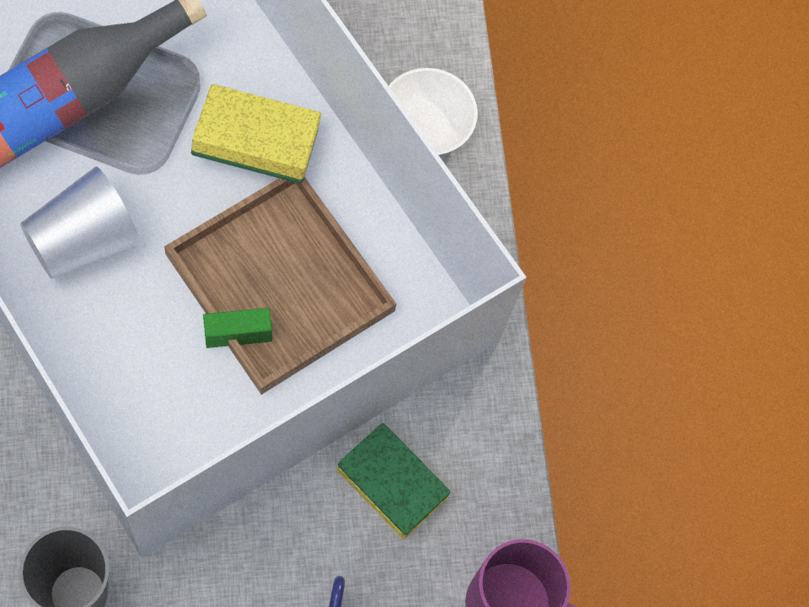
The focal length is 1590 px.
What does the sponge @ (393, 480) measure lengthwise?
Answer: About 0.09 m.
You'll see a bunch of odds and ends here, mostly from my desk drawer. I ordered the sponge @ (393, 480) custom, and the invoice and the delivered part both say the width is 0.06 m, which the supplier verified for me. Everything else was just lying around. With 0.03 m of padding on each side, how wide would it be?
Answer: 0.12 m.
